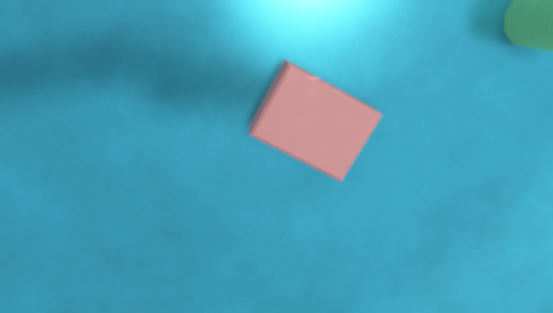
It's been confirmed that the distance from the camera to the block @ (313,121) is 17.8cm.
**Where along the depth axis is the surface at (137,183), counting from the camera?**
19.4cm

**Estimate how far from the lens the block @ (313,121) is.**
17.8cm

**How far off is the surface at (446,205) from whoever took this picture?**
20.6cm

